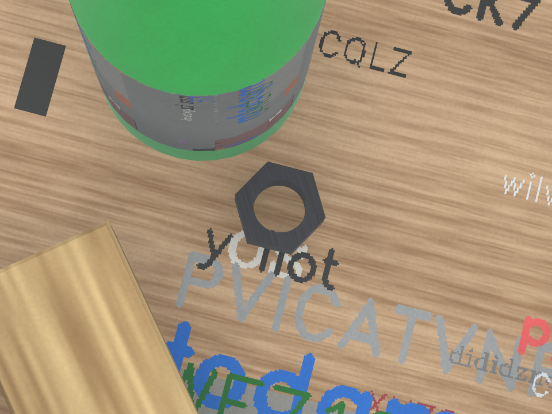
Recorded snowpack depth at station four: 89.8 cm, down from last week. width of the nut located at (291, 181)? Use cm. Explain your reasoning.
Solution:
Depth ≈ 37.4 cm
Opposite edges: (246, 241), (313, 174)
Size in pixels = √((313 - 246)² + (241 - 174)²) = 95 px
Focal length ≈ 1570 px
Actual size = depth · size in pixels / focal length = 37.4 · 95 / 1570 = 2.3 cm
